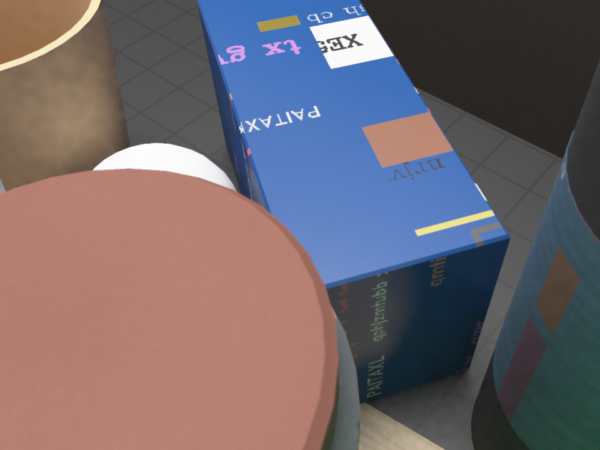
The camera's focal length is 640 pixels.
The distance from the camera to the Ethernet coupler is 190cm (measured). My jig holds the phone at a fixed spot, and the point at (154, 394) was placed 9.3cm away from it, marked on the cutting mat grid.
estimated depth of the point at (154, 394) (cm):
9.3
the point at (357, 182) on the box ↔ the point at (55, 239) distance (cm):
8.2
